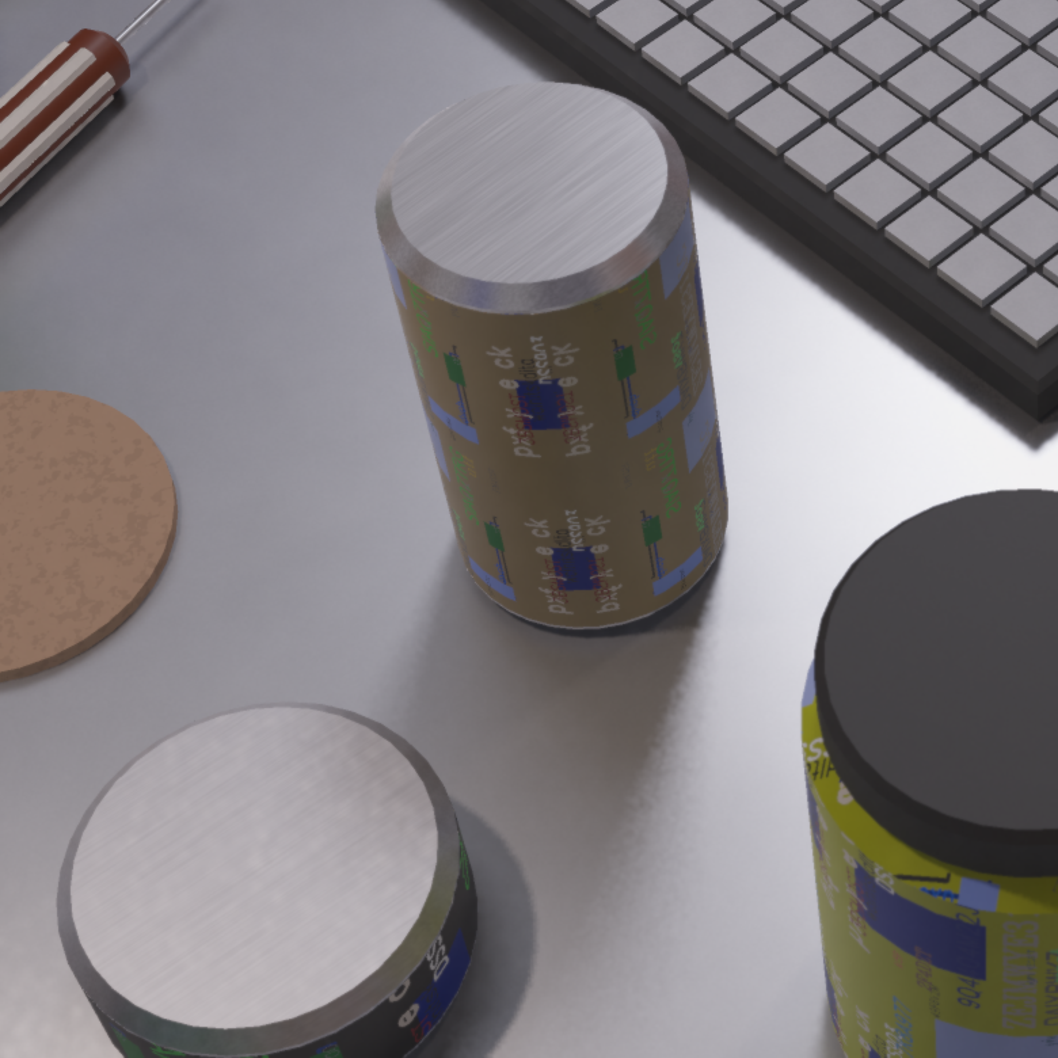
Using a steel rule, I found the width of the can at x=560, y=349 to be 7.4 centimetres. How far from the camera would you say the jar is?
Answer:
The z-distance from the camera to the jar is 55.2 centimetres.
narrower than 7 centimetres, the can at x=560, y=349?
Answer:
no
